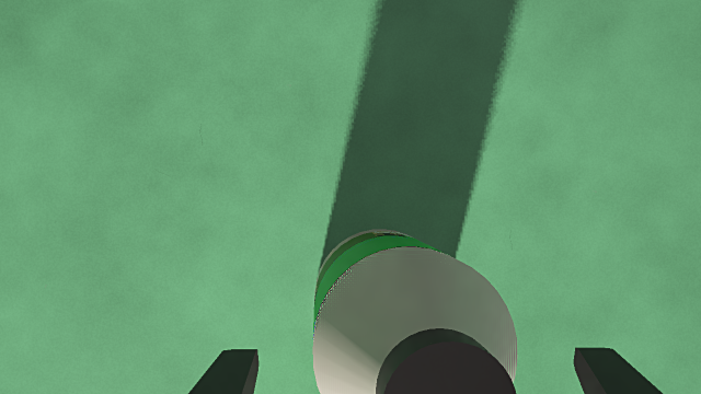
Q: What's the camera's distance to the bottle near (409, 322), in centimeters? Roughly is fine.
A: 15
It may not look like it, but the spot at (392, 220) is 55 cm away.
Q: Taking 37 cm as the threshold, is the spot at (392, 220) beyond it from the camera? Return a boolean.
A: True
